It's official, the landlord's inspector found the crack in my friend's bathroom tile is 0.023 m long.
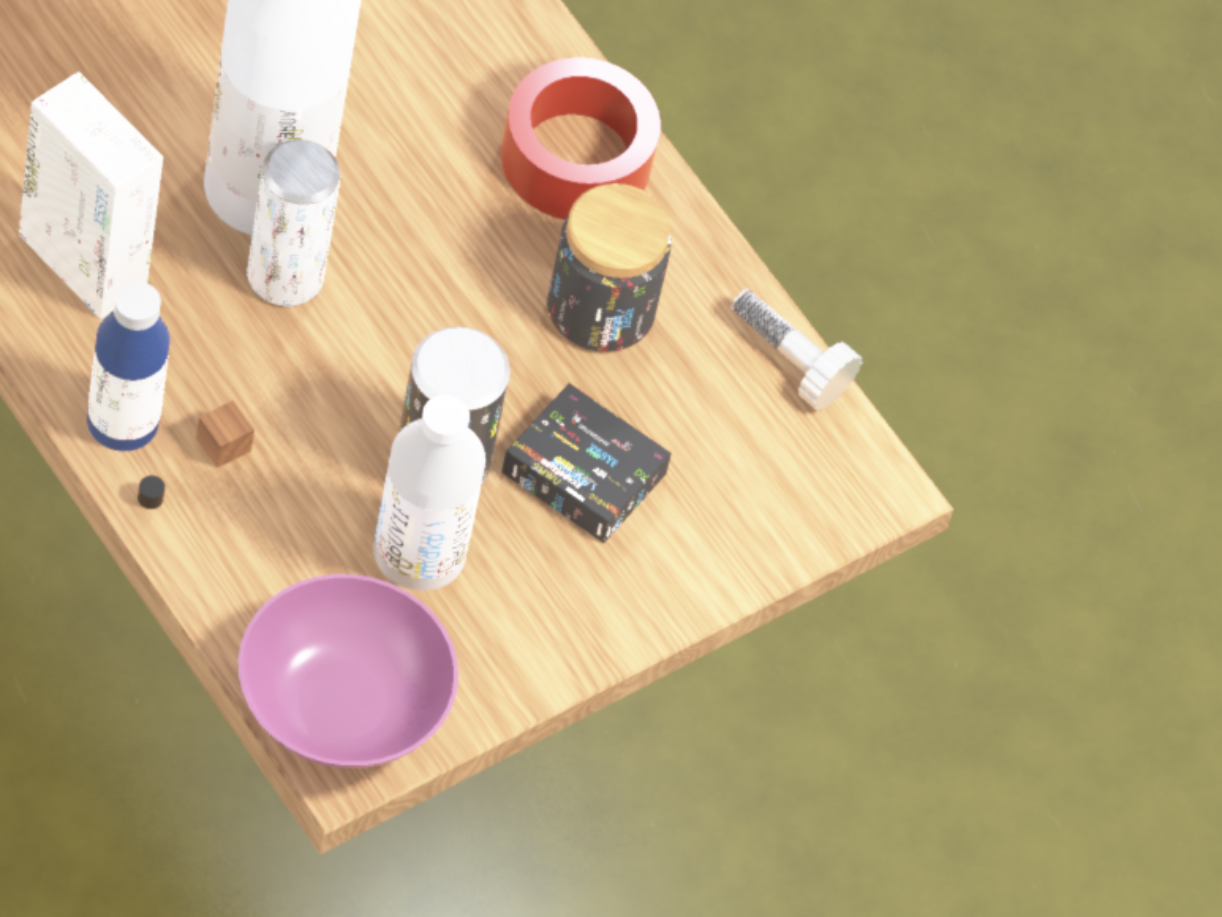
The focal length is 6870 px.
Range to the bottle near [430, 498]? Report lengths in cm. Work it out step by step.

Physical size ≈ 6.1 cm
Edges: (386, 483), (476, 501)
Size in pixels = √((476 − 386)² + (501 − 483)²) = 92 px
Distance = focal length × physical size / size in pixels = 6870 × 6.1 / 92 = 455.5 cm
